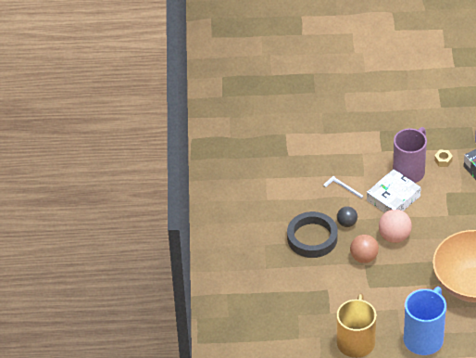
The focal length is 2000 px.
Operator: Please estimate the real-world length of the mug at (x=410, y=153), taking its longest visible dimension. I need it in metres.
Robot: 0.1 meters.
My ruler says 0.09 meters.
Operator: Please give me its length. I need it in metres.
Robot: 0.09 meters.
